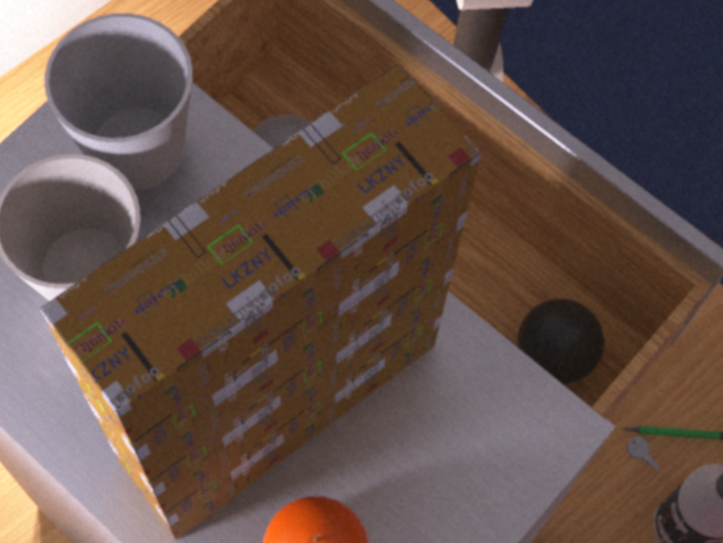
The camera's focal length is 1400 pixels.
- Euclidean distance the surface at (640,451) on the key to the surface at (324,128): 1.017 m
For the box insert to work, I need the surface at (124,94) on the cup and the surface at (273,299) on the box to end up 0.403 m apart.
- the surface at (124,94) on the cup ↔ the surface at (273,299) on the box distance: 0.372 m
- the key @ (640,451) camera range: 1.575 m
